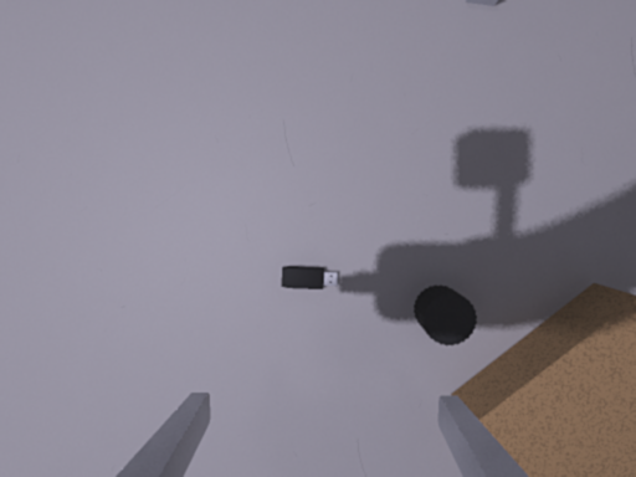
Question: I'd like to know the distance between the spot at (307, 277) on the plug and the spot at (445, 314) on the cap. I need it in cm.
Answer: Approximately 11.7 cm

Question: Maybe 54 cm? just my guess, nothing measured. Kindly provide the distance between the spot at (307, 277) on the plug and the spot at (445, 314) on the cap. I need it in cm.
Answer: Approximately 11.7 cm

